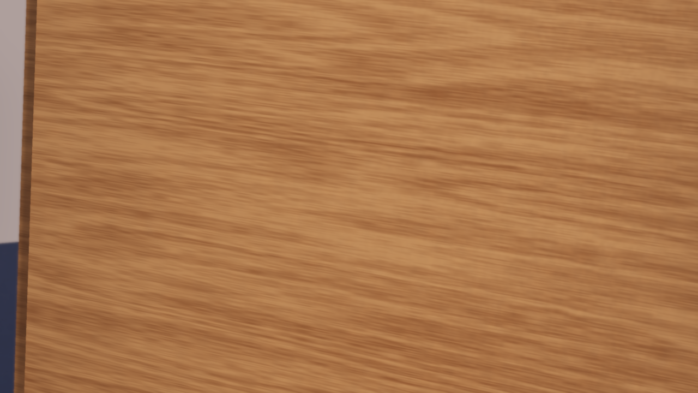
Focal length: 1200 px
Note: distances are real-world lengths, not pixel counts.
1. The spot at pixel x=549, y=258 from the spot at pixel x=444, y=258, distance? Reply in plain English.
In the real scene, the spot at pixel x=549, y=258 and the spot at pixel x=444, y=258 are separated by 2.9 centimetres, point to point.
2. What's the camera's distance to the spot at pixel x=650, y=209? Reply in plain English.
Measured from the camera, the spot at pixel x=650, y=209 is 30.5 centimetres away.
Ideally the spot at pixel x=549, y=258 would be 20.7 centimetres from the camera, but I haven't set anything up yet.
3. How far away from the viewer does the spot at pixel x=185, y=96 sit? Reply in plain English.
The depth at the spot at pixel x=185, y=96 is 35.4 centimetres.
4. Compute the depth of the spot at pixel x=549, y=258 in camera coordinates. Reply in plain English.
The spot at pixel x=549, y=258 has a depth from the camera of 31.7 centimetres.
